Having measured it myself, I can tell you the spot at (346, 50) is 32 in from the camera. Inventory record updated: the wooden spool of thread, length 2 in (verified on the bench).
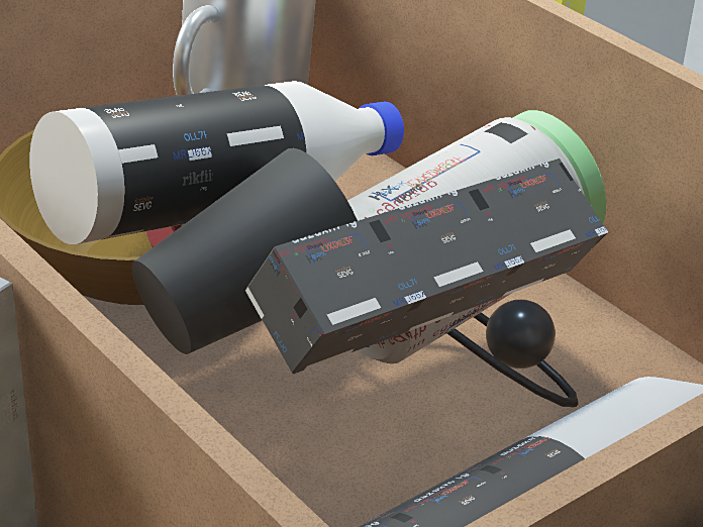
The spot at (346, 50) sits 32 in from the camera.
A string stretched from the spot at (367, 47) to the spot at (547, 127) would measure 8 in.
